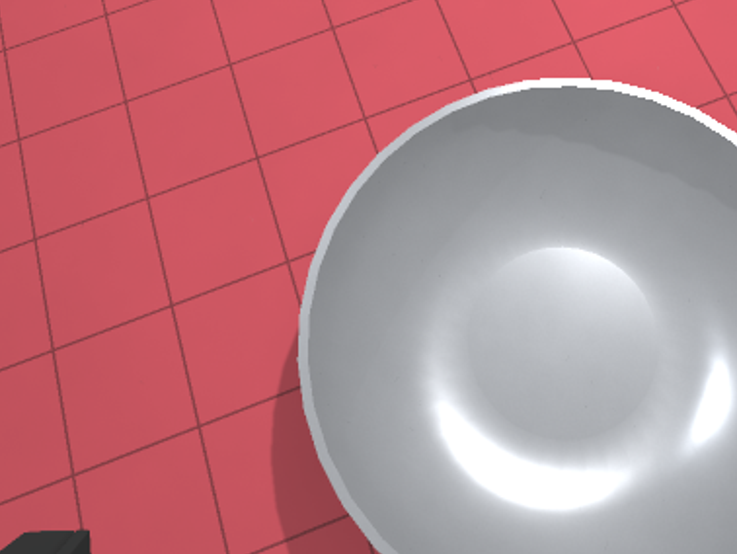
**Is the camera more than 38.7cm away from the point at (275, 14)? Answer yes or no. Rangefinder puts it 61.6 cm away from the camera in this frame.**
yes

